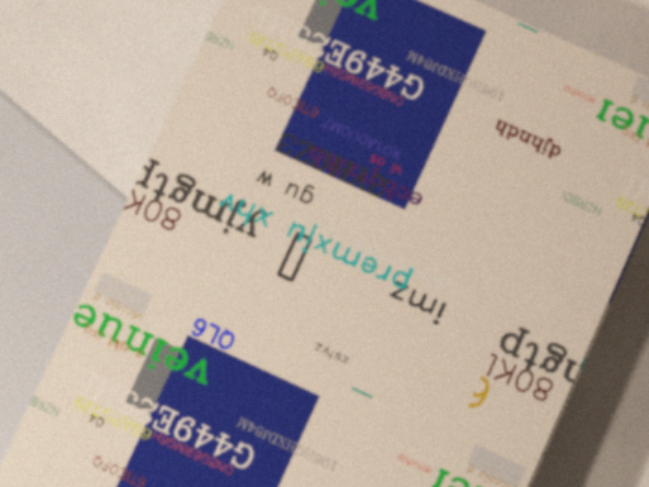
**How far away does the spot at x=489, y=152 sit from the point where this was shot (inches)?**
Around 16 in.

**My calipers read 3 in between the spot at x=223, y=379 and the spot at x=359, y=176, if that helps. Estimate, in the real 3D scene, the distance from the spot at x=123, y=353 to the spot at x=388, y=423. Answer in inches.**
Around 3 in.

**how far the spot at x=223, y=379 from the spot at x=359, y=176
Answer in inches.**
3 in.

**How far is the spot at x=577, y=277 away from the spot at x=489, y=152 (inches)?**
Around 2 in.

